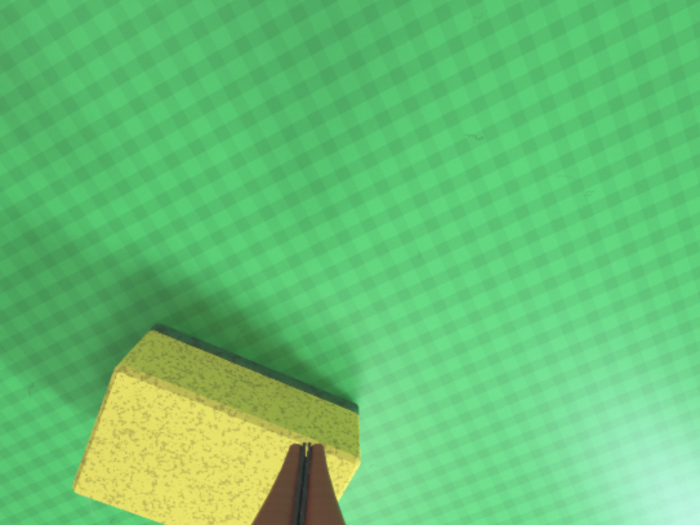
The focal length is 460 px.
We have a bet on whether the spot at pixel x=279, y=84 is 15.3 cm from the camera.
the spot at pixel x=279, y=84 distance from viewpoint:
17.3 cm
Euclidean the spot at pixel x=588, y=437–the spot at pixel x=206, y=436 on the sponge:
17.5 cm
